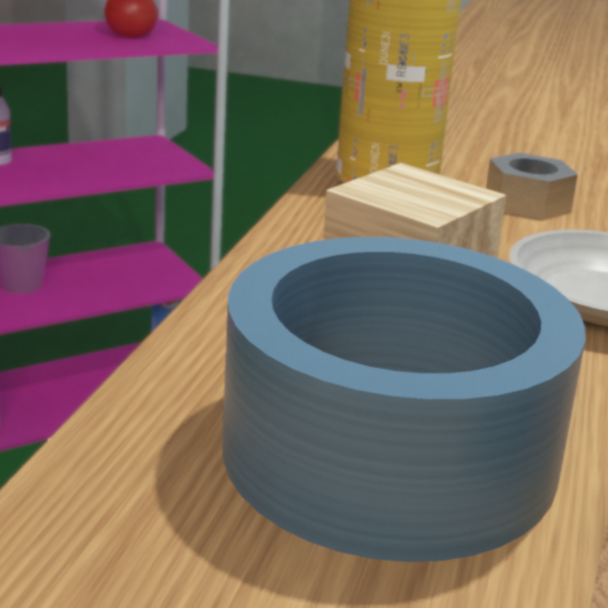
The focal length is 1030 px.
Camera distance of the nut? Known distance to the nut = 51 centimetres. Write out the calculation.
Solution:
Depth ≈ 51.0 cm (from the question)
No estimate is needed, so the answer is 51.0 cm.
